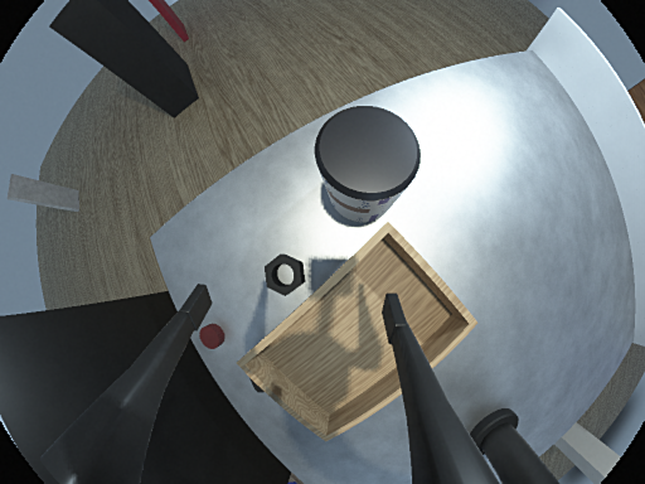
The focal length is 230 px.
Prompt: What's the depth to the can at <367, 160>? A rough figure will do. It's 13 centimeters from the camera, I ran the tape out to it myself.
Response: 13 centimeters

